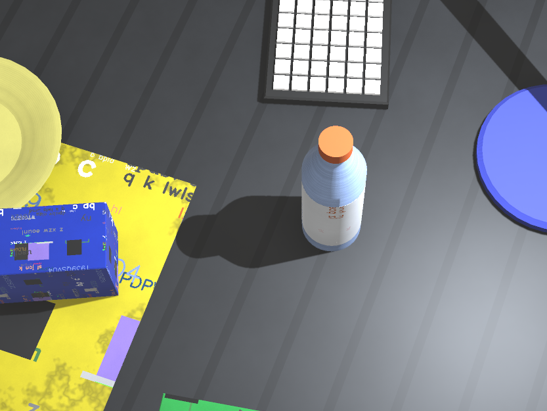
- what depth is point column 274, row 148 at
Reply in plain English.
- Approximately 1192 mm.
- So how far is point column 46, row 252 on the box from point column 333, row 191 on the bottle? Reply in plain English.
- My estimate is 271 mm.
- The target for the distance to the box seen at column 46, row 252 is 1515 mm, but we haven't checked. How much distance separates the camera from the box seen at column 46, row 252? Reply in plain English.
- It's about 1067 mm away.
